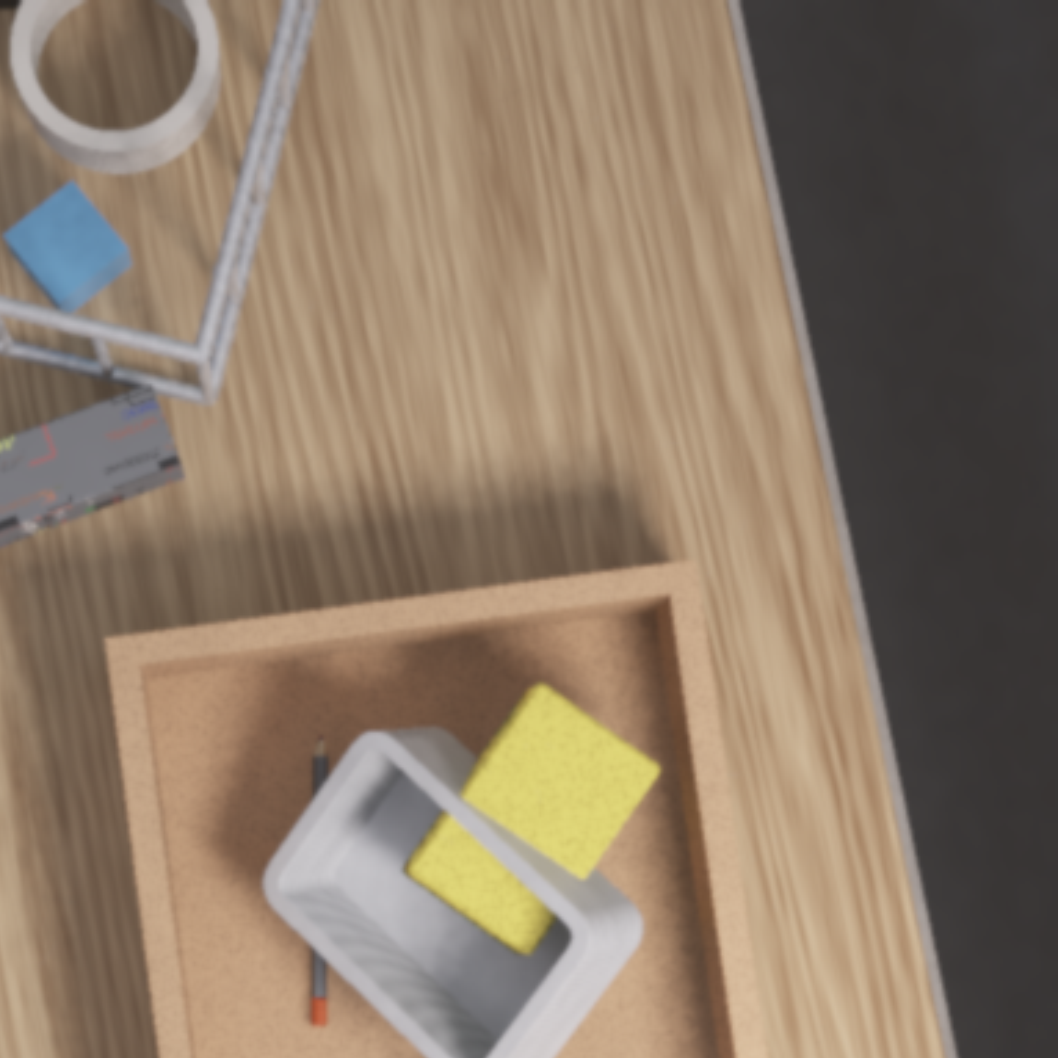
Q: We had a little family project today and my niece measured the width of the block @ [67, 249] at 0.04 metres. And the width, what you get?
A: 0.04 metres.
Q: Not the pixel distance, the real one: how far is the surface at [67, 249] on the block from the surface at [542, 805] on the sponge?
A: Roughly 0.32 metres.
